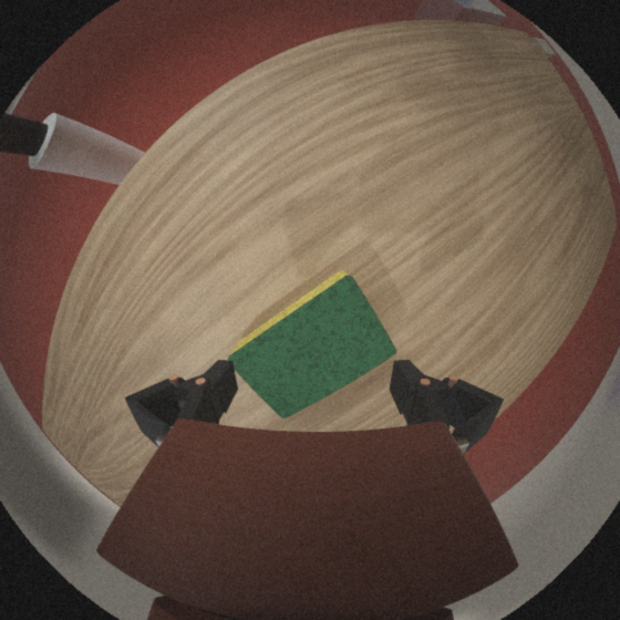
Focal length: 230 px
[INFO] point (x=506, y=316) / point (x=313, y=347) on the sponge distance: 8.7 inches
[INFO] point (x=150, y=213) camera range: 5.9 inches
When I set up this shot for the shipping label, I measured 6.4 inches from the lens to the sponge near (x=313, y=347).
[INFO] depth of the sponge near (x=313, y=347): 6.4 inches
